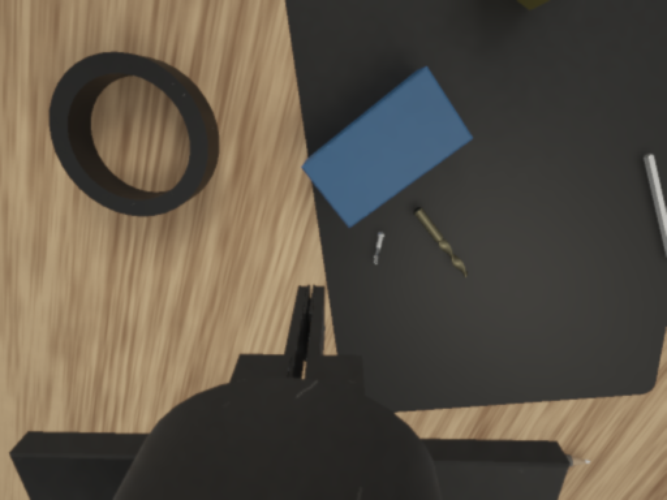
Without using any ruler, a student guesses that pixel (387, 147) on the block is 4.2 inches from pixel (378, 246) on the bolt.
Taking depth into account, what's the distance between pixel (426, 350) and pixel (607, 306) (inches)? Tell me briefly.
5.5 inches
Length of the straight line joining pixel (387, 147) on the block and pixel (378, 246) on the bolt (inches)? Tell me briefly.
Roughly 3.1 inches in a straight line.
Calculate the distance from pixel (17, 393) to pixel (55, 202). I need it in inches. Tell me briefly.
Straight line: 7.5 inches.
